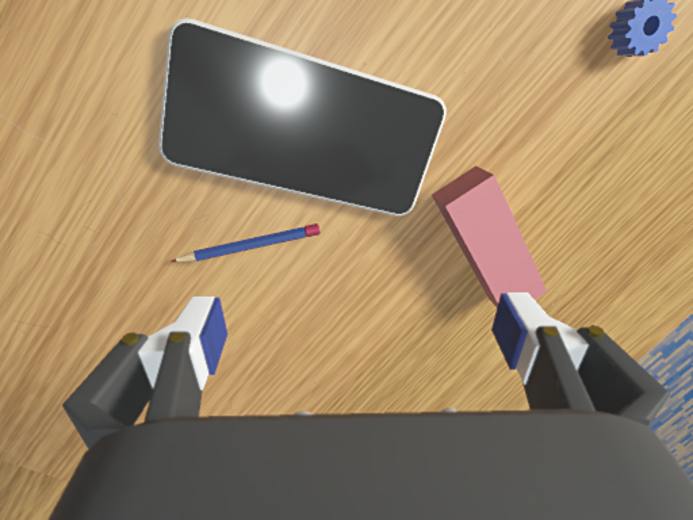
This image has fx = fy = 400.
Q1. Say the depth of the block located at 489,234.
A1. About 25.6 cm.

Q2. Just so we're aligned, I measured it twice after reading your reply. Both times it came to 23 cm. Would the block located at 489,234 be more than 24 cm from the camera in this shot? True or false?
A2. False.

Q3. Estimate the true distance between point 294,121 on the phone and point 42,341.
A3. About 19.9 cm.

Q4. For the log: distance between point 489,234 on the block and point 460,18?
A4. About 11.3 cm.

